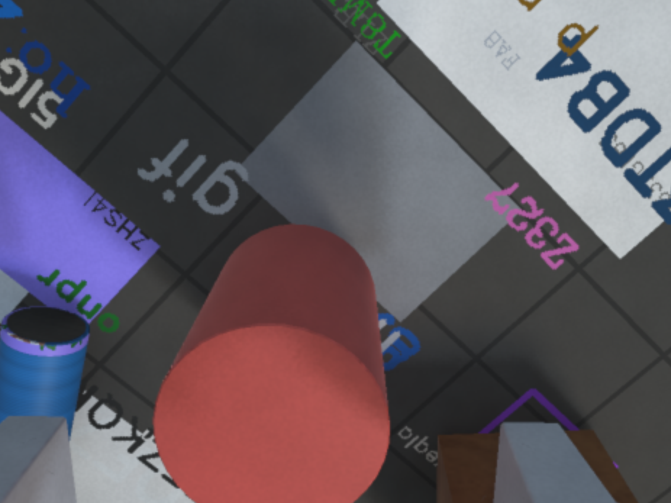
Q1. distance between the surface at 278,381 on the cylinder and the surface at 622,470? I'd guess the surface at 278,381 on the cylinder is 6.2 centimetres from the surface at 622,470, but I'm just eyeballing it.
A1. 11.5 centimetres

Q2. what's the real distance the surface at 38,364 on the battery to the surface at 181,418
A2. 5.6 centimetres

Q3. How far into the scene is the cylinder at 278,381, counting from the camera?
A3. 10.4 centimetres

